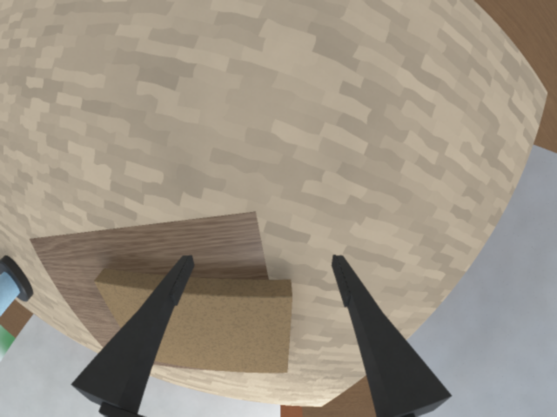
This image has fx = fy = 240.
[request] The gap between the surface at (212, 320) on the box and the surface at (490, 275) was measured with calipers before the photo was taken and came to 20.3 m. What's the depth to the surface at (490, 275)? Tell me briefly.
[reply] Estimated at 13.5 inches.
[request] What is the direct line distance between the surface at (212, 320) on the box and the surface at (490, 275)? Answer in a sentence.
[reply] It looks closer to 20.3 inches, so I'd double-check that 20.3 m.
